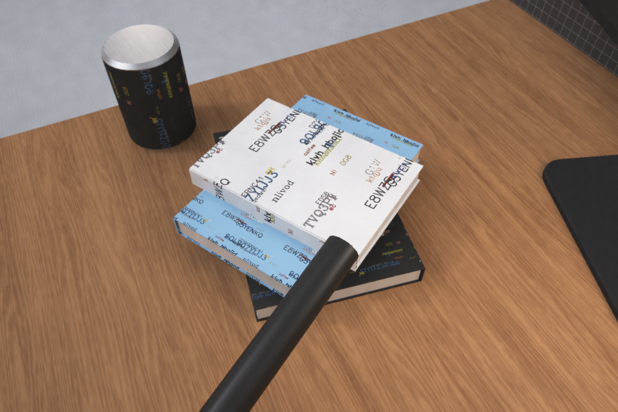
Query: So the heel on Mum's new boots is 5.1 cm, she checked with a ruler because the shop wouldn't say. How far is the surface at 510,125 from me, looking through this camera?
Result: ~59.1 cm
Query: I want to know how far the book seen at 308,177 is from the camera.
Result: ~45.5 cm
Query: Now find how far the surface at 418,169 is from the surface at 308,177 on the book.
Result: ~9.8 cm
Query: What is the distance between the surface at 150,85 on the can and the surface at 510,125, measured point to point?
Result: ~39 cm
